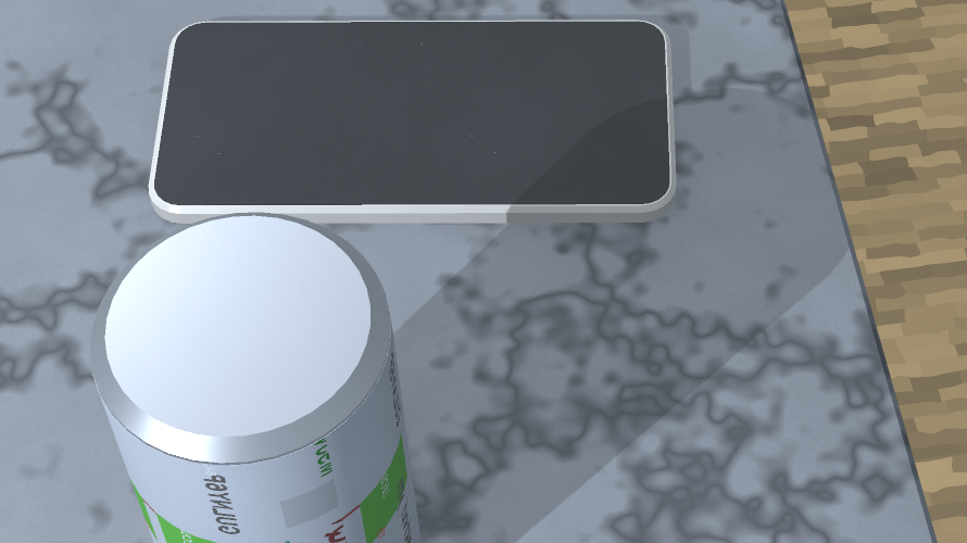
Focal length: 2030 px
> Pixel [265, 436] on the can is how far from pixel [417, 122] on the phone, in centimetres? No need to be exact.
Straight line: 21 cm.
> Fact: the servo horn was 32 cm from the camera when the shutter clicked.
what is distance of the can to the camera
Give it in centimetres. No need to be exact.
About 43 cm.
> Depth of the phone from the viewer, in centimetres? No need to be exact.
It's roughly 62 cm from the lens.
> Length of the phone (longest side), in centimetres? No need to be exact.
Roughly 16 cm at its longest.
